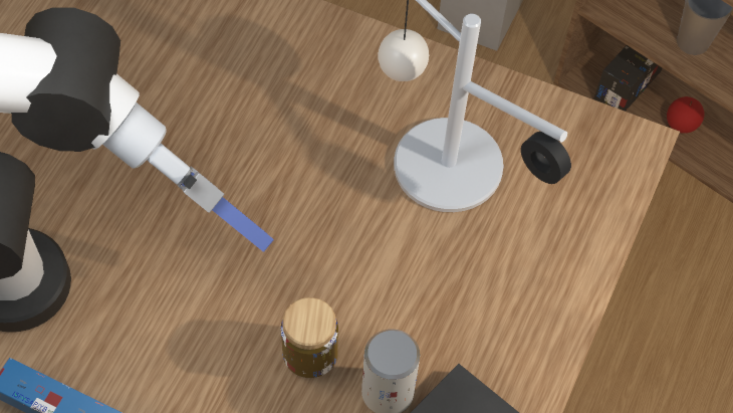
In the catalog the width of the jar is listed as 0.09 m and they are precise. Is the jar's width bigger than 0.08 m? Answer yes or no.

yes

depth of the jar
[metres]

roughly 1.87 m

